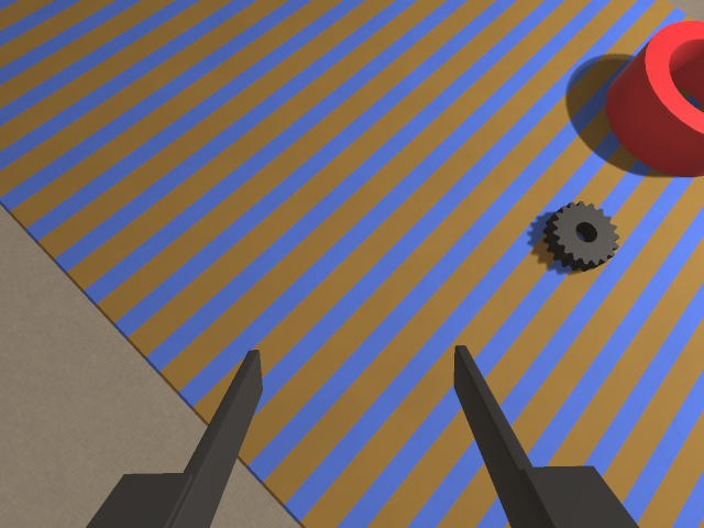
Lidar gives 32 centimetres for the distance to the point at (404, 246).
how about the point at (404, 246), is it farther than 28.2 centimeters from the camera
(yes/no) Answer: yes
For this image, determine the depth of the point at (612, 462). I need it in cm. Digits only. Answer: 28.5
